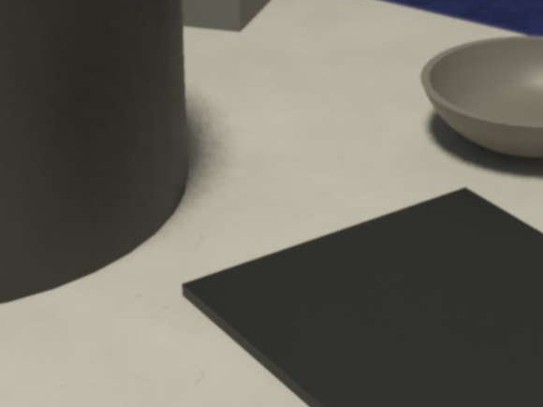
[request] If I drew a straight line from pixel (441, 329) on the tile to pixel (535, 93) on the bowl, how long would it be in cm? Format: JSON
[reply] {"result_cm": 16.3}
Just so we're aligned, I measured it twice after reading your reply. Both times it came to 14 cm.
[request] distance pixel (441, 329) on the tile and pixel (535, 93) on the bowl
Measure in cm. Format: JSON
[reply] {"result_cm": 14}
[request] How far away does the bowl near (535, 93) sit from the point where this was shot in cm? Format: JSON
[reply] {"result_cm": 45.3}
